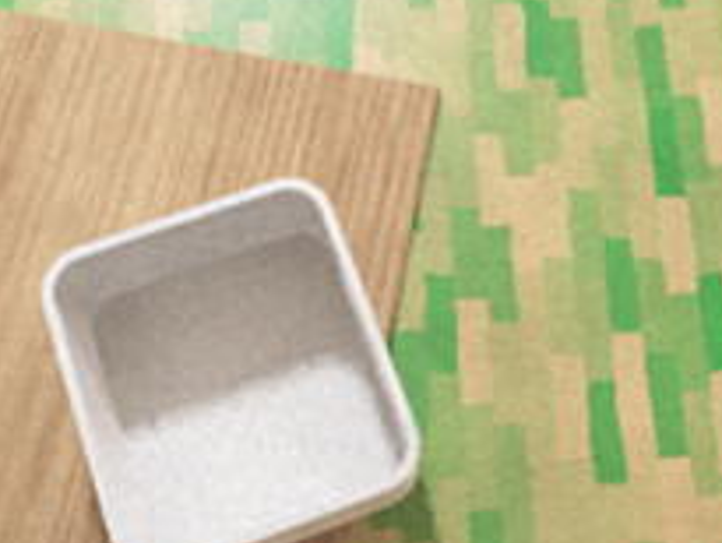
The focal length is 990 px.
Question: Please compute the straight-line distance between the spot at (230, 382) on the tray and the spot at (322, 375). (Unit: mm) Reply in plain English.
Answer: Straight-line distance, the spot at (230, 382) on the tray to the spot at (322, 375): 34 mm.

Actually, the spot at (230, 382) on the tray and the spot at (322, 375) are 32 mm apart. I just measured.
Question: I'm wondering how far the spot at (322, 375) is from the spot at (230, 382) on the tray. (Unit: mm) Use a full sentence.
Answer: The segment joining the spot at (230, 382) on the tray and the spot at (322, 375) has a length of 32 mm.

